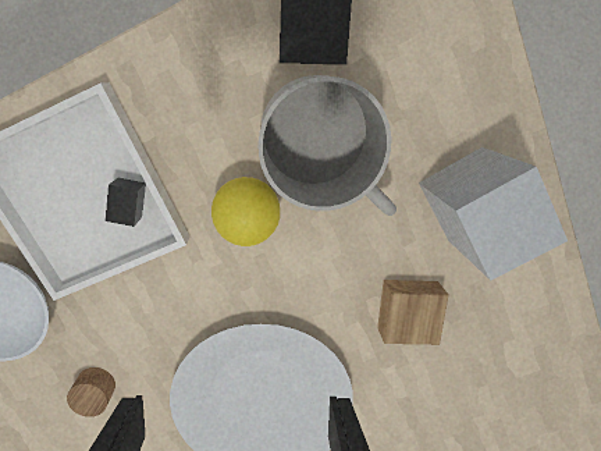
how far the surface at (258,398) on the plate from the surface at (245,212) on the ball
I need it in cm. 21.8
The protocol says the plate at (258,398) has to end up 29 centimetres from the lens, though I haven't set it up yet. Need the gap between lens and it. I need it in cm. 46.8
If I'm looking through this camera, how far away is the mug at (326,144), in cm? 39.3
